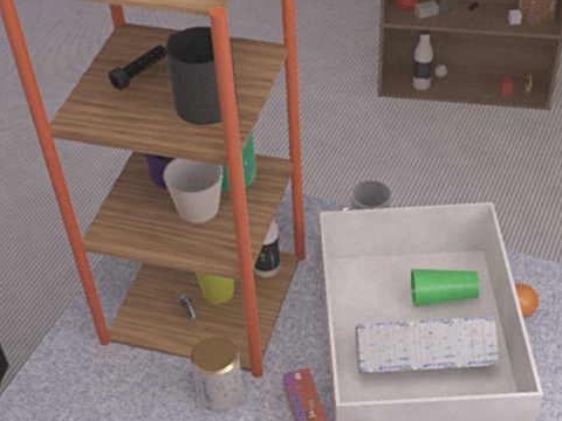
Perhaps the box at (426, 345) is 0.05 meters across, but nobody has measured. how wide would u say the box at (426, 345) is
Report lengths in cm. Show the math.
Distance ≈ 153.0 cm
Edges: (425, 320), (428, 368)
Size in pixels = √((428 − 425)² + (368 − 320)²) = 48 px
Focal length ≈ 970 px
Actual size = distance × size in pixels / focal length = 153.0 × 48 / 970 = 7.6 cm
